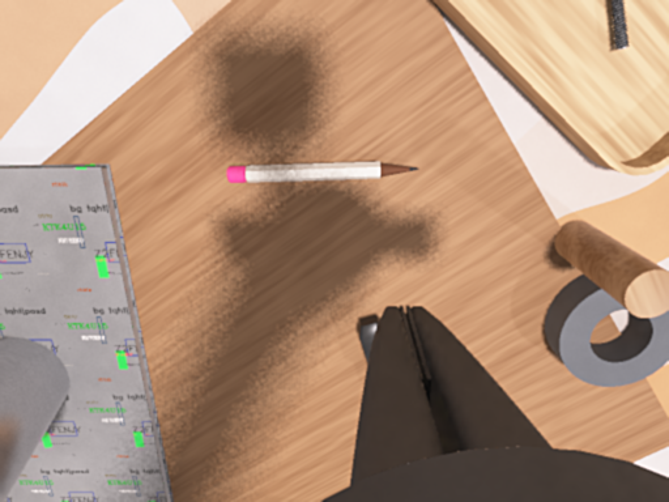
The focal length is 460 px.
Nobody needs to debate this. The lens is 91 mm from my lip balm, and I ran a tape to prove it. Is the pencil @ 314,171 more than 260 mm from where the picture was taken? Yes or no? No
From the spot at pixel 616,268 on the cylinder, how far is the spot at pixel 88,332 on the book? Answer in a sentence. I'd say 264 mm.
